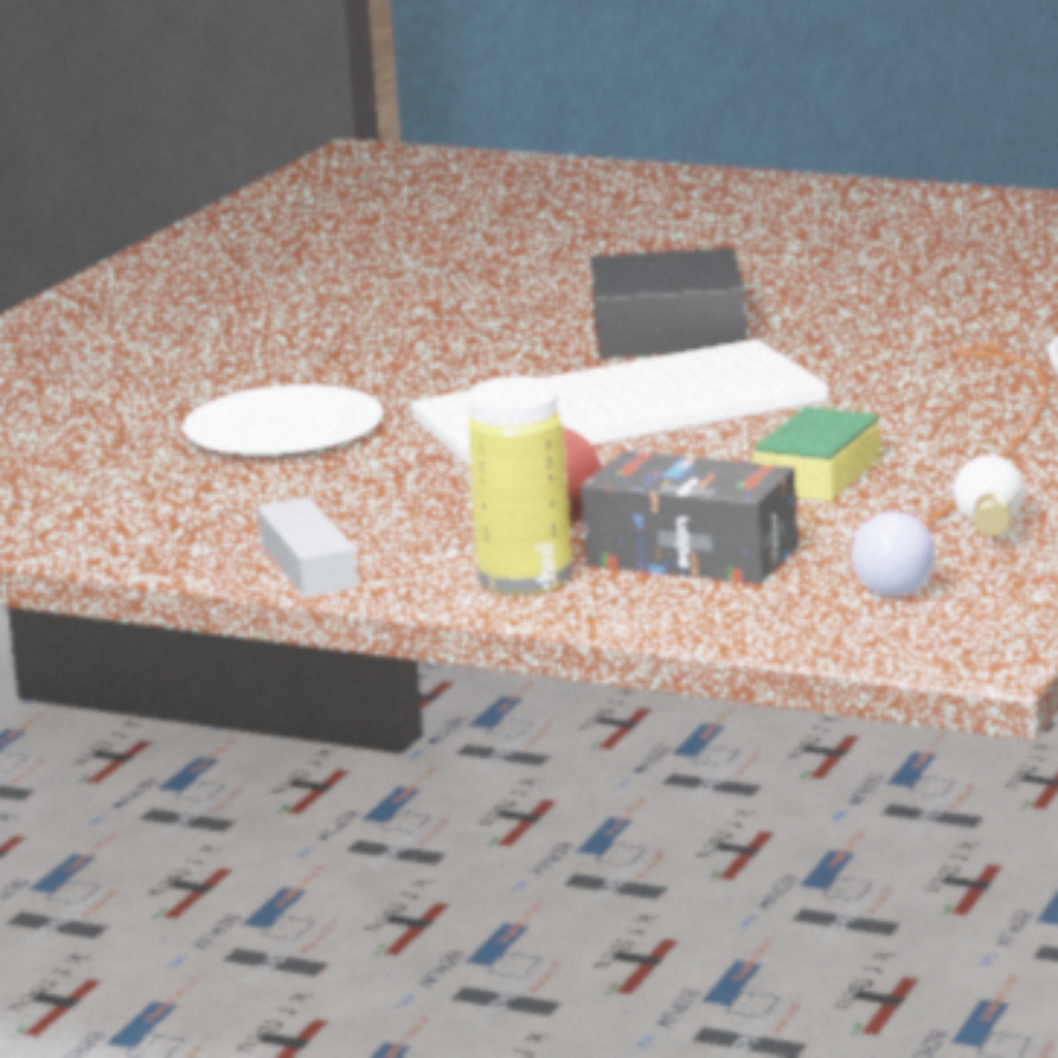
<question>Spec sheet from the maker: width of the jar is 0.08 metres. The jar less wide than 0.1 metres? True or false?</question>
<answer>true</answer>
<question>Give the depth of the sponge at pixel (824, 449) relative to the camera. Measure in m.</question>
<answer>The depth is 3.29 metres.</answer>
